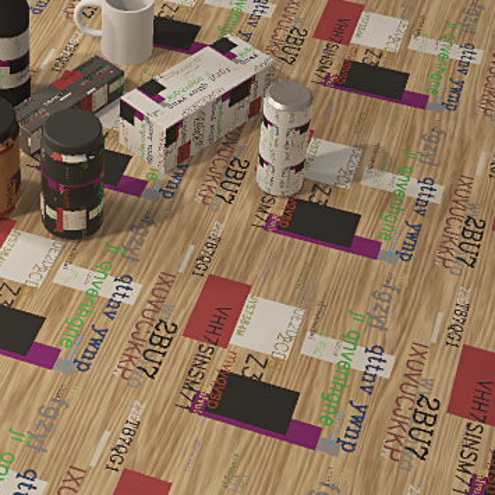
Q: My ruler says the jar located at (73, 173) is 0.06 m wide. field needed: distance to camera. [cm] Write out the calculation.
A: Physical size = 6.0 cm (given)
Endpoints: (41, 174), (103, 174)
Apparent size = 103 - 41 = 62 px
Focal length: about 1530 px
Distance from the camera = focal length * physical size / apparent size = 1530 * 6.0 / 62 = 148.1 cm
